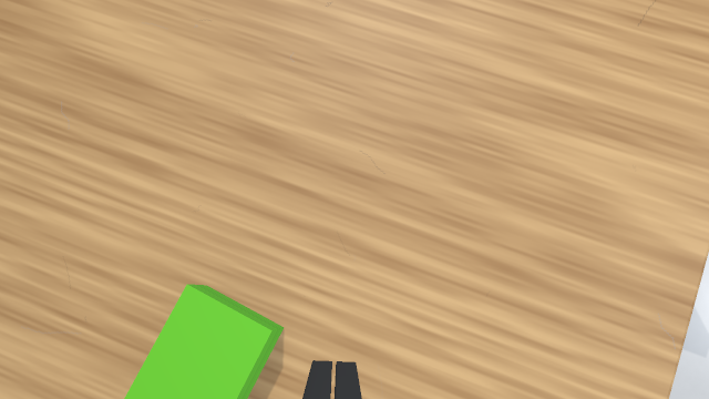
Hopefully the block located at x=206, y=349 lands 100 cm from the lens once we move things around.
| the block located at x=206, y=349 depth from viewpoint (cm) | 24 |
